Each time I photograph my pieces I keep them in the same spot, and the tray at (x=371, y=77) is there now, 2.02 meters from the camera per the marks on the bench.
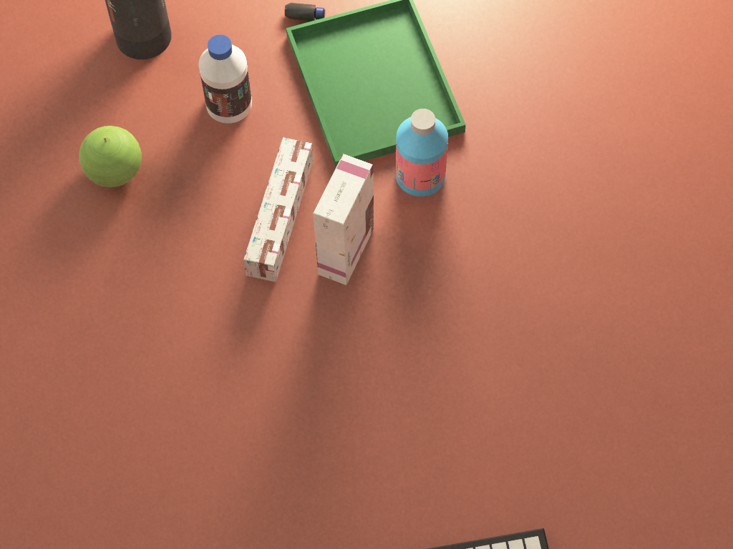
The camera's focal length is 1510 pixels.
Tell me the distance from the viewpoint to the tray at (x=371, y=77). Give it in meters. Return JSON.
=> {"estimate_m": 2.02}
